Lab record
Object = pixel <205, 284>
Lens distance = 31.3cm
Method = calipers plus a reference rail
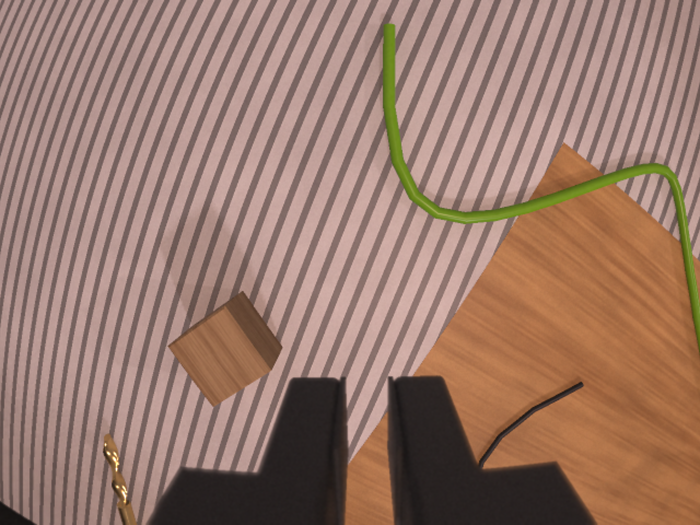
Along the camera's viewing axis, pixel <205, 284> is 31.3cm out.
